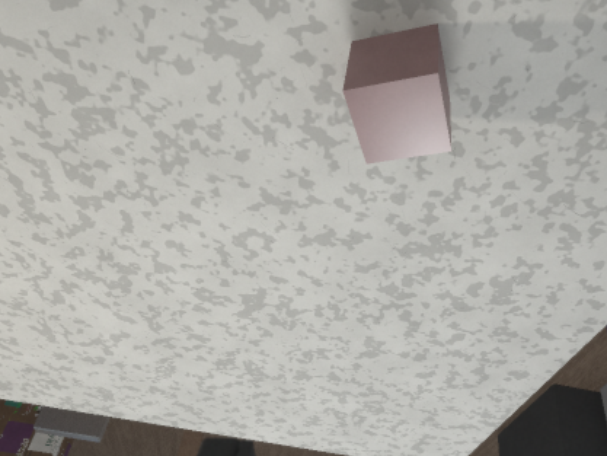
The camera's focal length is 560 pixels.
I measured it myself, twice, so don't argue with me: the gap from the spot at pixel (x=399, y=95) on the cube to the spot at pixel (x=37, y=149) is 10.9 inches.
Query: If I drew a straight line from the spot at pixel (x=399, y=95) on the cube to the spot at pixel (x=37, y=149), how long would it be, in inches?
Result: 10.9 inches.
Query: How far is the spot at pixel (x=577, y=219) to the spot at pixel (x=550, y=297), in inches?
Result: Roughly 3.8 inches.
